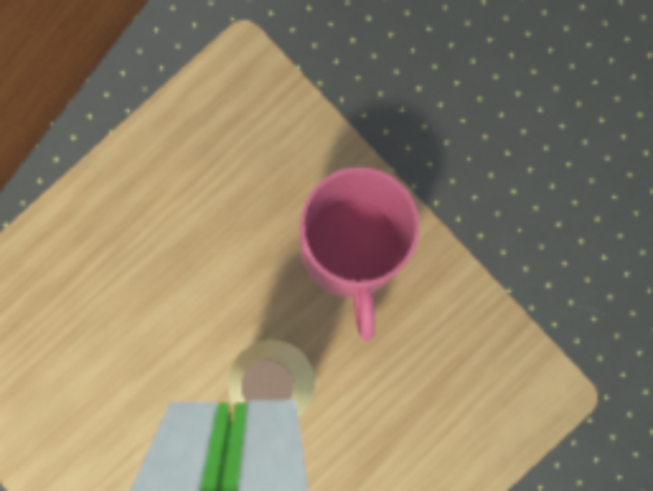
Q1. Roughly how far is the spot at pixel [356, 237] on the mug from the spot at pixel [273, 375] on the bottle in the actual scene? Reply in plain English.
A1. Around 19.5 centimeters.

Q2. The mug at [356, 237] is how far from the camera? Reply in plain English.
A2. 53.6 centimeters, roughly.

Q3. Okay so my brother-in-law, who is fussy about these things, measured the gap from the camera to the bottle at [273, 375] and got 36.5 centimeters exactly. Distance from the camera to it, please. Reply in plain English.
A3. You said it's 36.5 centimeters.

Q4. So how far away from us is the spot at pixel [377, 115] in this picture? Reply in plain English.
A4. 55.8 centimeters from the camera.

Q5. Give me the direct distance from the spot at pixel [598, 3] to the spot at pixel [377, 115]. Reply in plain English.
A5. It comes to 20.4 centimeters.

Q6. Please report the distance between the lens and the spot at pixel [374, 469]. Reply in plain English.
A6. The camera is 50.8 centimeters from the spot at pixel [374, 469].

